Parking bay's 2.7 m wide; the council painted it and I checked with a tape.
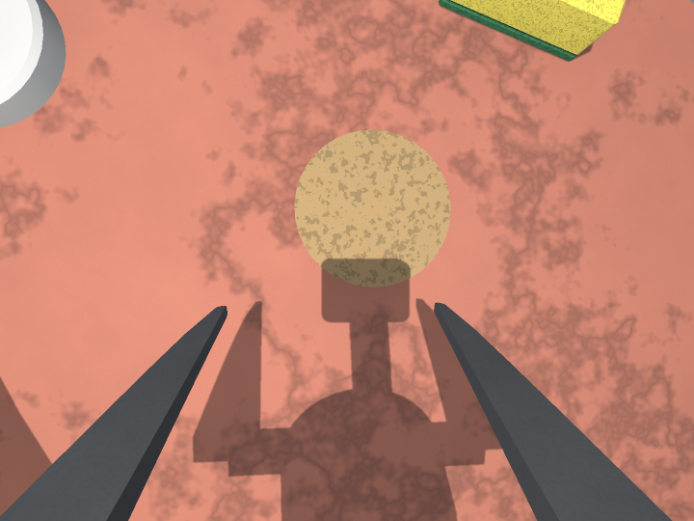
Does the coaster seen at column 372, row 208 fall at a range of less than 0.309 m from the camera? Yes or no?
Yes
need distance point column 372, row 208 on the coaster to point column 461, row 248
Around 0.061 m
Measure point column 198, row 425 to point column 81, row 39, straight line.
Around 0.232 m
